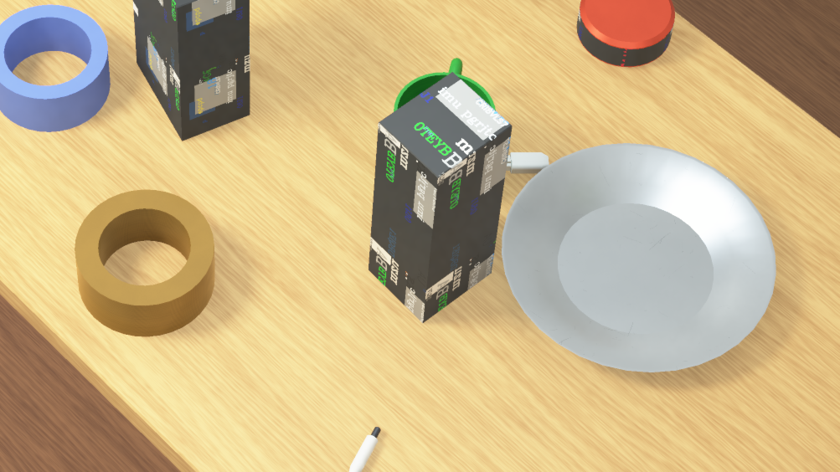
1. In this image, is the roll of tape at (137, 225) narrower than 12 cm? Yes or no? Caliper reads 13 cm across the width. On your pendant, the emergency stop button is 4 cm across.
no
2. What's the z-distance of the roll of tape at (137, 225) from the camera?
approx. 242 cm
